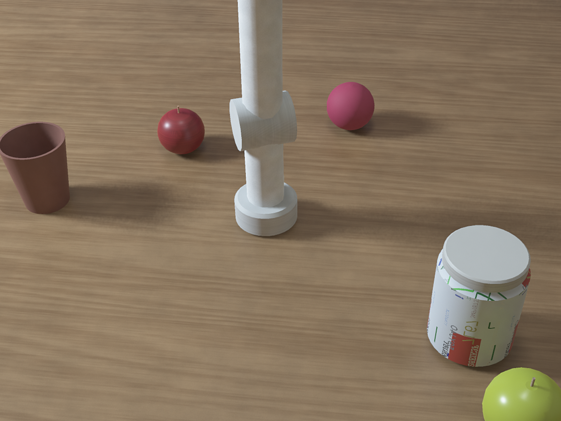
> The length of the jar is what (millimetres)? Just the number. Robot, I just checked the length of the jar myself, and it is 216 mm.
216
